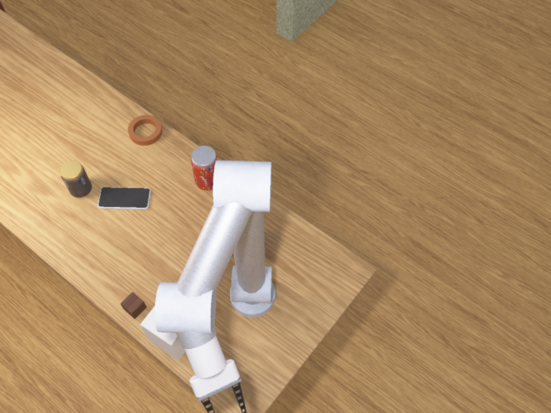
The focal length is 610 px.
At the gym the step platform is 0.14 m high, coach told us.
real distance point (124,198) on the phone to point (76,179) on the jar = 0.16 m
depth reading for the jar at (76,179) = 1.84 m
